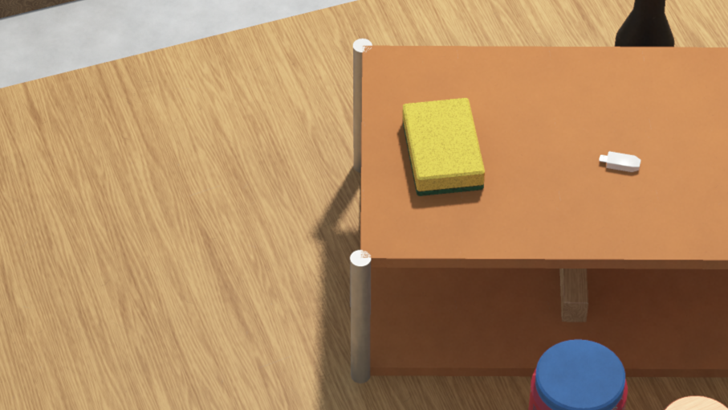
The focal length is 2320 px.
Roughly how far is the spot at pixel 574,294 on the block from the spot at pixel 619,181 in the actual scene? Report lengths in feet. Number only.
0.5
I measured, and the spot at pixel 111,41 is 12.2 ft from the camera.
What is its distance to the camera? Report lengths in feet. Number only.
12.2
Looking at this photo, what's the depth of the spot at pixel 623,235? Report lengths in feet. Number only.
7.4
